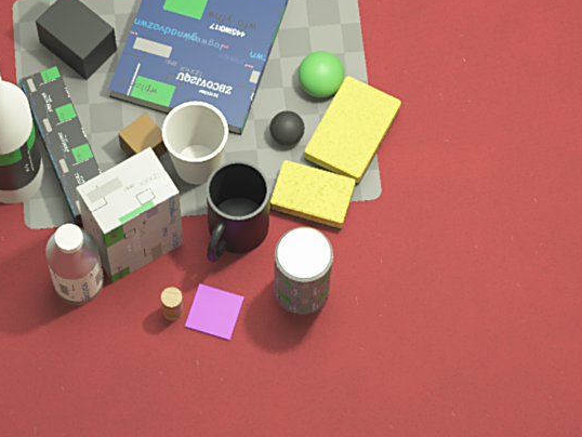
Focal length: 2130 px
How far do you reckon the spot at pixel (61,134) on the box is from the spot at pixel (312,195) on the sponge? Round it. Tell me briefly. Roughly 31 cm.
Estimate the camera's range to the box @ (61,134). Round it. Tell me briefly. It's about 256 cm away.
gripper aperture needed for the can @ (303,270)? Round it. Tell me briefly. Around 6 cm, I'd say.
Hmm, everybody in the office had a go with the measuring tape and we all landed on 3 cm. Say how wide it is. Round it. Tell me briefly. 3 cm wide.
